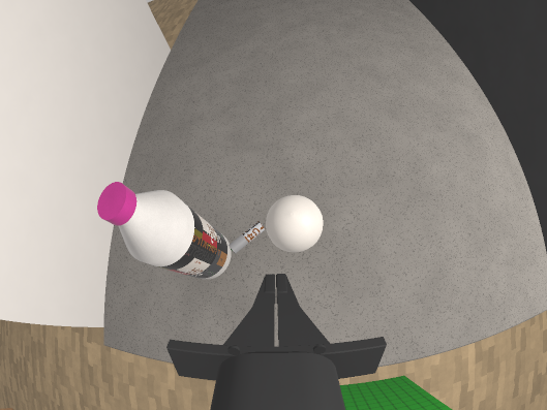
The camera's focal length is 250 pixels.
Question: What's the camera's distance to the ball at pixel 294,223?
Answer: 25.8 centimetres

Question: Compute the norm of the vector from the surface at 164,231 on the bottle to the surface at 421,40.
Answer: 66 centimetres

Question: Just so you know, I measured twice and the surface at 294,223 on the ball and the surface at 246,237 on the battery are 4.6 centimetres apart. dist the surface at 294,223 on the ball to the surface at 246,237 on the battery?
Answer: 4.6 centimetres

